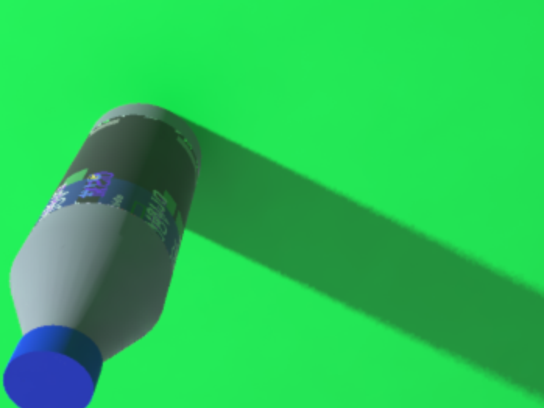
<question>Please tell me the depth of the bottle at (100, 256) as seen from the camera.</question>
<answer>about 0.289 m</answer>
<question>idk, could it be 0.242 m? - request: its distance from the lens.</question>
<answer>about 0.289 m</answer>
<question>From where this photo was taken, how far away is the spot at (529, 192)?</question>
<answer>about 0.414 m</answer>
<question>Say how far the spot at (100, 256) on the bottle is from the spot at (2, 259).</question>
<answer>about 0.185 m</answer>
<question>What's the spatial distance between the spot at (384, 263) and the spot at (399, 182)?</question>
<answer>about 0.054 m</answer>
